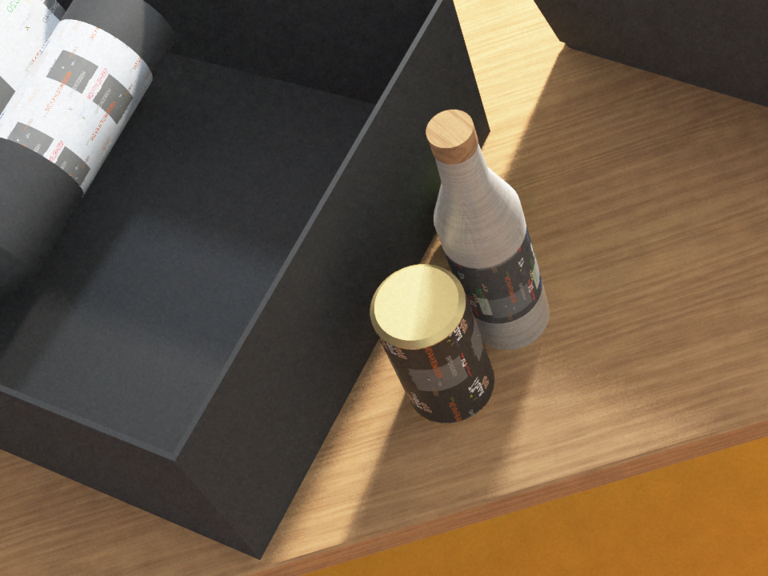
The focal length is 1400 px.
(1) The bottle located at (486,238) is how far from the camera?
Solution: 36.3 in
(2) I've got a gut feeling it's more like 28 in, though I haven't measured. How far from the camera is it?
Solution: 36.3 in
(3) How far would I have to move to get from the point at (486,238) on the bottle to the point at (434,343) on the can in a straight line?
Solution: 3.1 in
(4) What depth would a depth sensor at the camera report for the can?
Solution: 36.3 in
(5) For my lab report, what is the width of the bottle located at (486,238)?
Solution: 2.3 in
